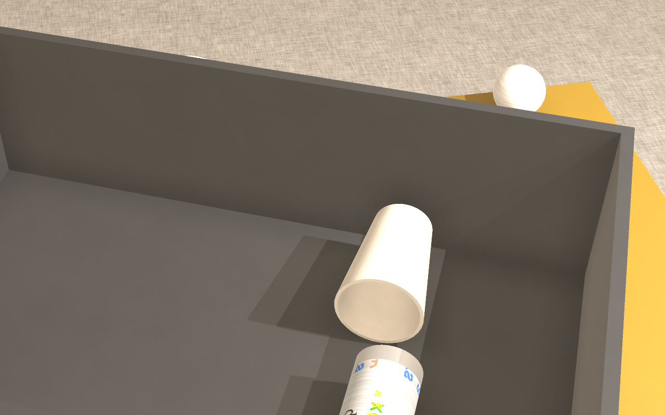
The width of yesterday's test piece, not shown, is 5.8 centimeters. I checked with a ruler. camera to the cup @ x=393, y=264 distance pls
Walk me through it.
True size: about 6.7 cm
Endpoints: (356, 256), (426, 291)
Apparent size = sqrt((426 - 356)^2 + (291 - 256)^2) = 78 px
Focal length: about 1070 px
Depth = focal length * true size / apparent size = 1070 * 6.7 / 78 = 91.9 cm
